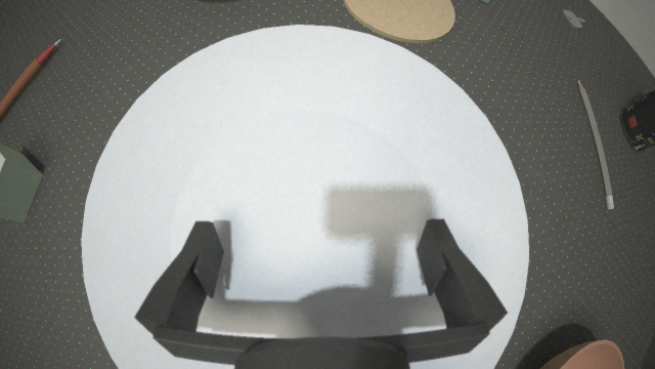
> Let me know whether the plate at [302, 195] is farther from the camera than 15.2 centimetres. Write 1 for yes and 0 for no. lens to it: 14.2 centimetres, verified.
0
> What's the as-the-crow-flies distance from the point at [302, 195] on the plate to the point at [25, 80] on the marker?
25 centimetres.
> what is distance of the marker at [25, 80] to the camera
14.2 centimetres.
